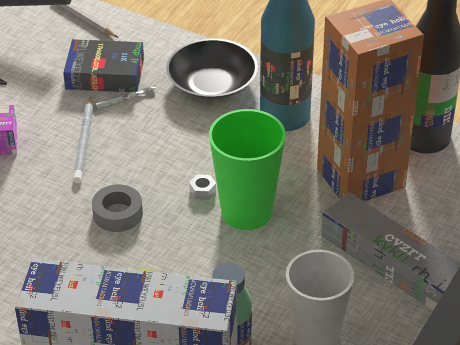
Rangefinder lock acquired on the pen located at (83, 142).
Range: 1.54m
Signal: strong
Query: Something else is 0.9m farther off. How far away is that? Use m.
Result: 2.44m
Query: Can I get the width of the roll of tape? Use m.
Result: 0.05m
